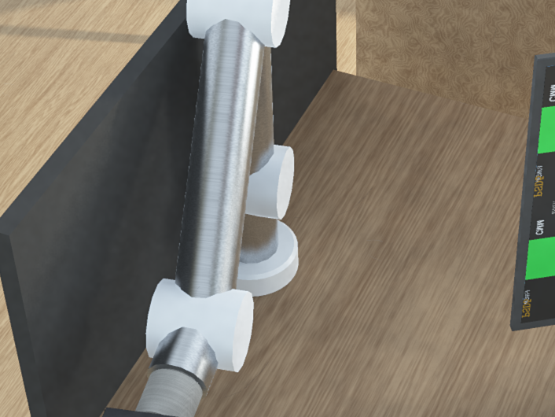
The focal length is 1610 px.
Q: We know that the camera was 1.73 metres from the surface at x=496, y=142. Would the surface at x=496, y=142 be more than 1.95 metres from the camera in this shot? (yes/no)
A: No.
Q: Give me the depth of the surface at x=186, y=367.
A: About 1.31 metres.
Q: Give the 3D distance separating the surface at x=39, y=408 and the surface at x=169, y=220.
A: About 0.23 metres.
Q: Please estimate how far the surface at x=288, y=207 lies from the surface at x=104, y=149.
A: About 0.37 metres.
